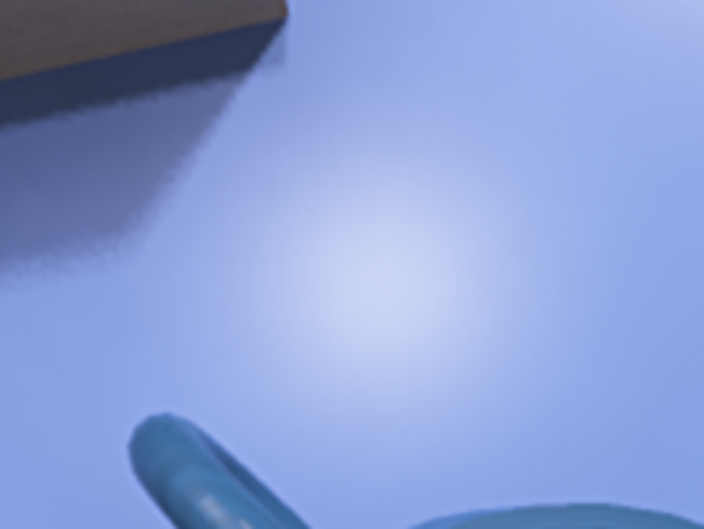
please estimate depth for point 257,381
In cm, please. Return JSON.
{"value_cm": 25.3}
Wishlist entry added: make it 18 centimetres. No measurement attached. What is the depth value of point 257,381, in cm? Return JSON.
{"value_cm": 25.3}
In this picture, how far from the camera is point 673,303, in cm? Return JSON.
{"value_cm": 25.5}
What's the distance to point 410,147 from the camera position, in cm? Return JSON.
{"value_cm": 26.1}
